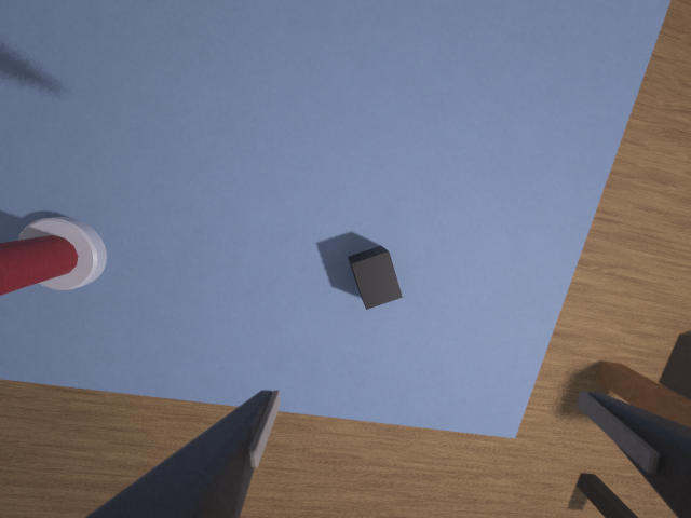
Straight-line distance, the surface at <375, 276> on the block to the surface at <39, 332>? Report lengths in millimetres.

451

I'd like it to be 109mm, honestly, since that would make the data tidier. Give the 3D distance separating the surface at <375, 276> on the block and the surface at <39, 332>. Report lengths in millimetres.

451

